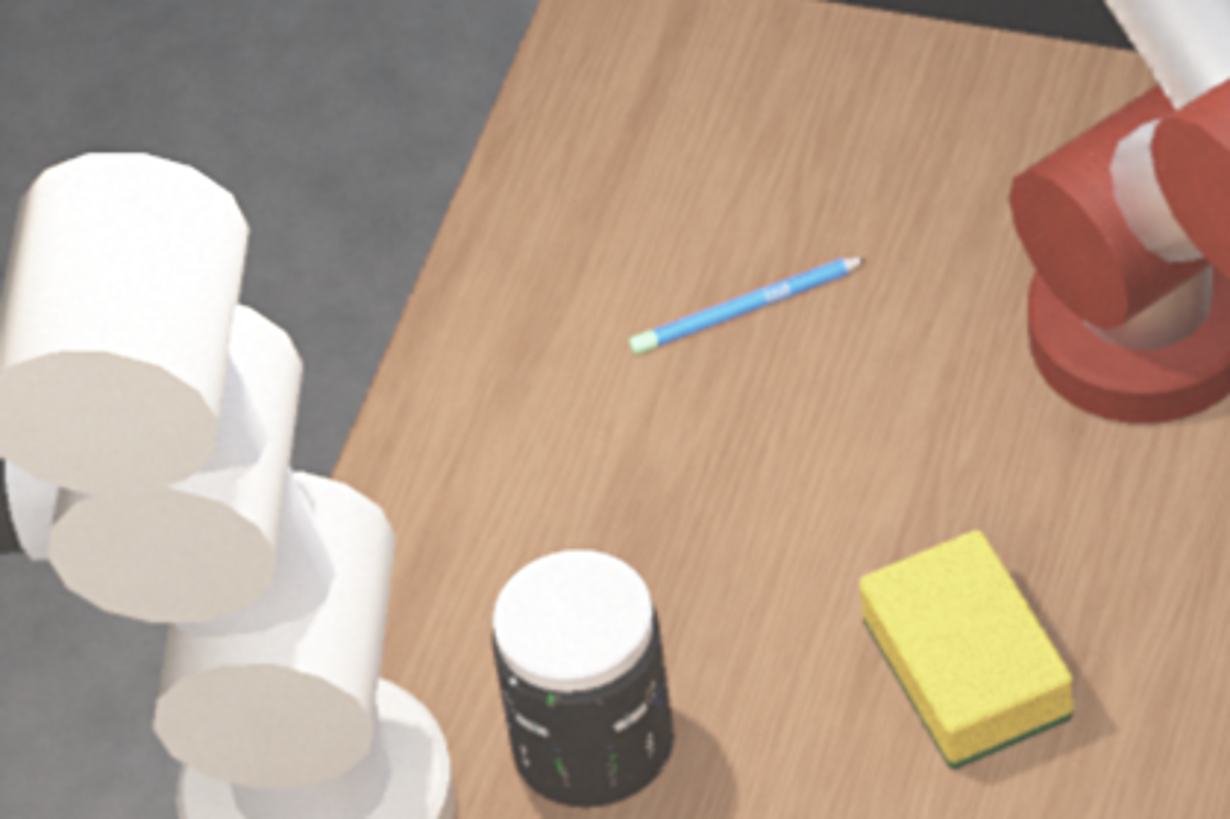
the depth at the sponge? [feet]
7.9 feet
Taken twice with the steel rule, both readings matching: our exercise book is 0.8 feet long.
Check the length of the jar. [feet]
0.4 feet
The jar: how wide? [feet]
0.3 feet
